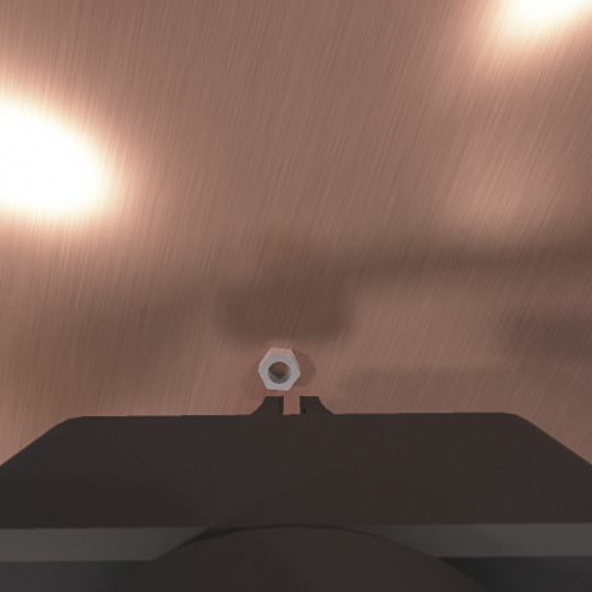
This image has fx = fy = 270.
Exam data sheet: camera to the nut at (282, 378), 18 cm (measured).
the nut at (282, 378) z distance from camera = 18 cm
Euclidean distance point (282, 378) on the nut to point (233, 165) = 14 cm
